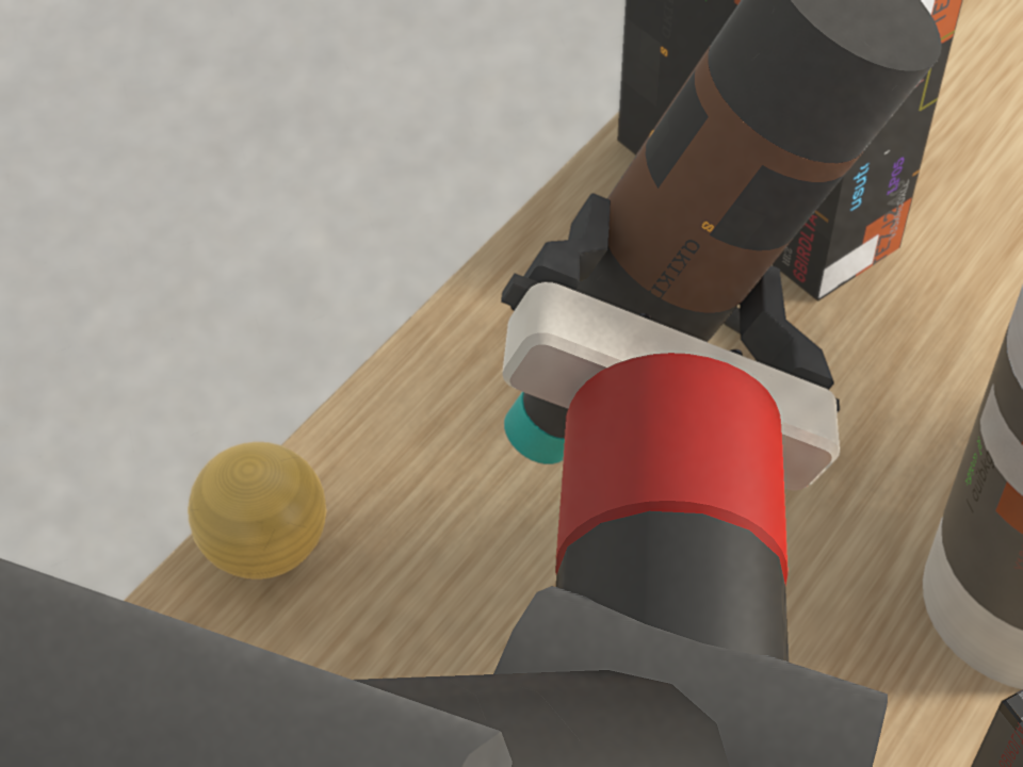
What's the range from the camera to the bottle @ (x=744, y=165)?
20.2 in.

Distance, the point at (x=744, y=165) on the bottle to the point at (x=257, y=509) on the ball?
9.9 in.

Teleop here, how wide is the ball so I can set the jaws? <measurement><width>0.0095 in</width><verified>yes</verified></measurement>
It looks closer to 2.2 in, so I'd double-check that 0.0095 in.

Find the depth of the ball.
25.5 in.

